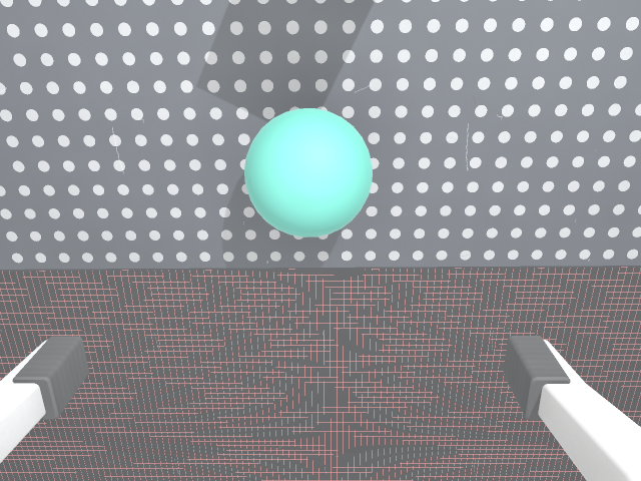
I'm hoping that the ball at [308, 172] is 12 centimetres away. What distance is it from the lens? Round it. 21 centimetres
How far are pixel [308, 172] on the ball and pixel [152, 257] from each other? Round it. 12 centimetres
